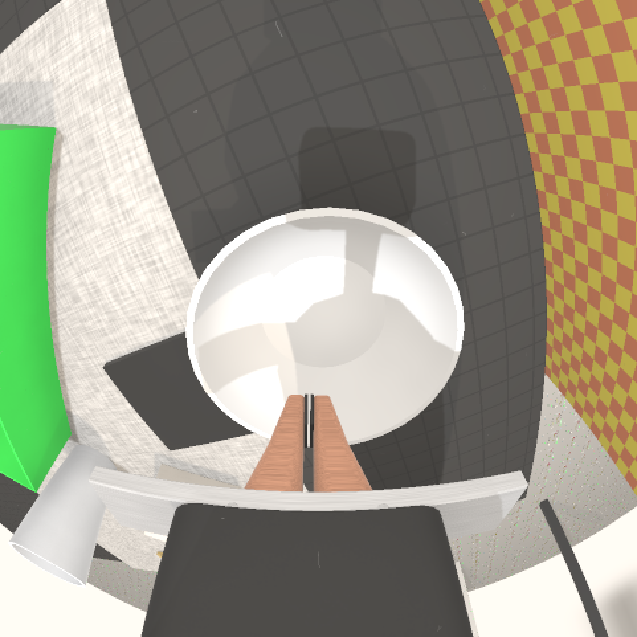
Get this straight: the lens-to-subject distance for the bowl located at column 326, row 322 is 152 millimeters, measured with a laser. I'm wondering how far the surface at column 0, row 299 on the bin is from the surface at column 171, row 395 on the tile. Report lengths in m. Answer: 0.104 m
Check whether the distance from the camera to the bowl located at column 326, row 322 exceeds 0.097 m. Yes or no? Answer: Yes
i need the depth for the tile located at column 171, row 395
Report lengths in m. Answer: 0.169 m
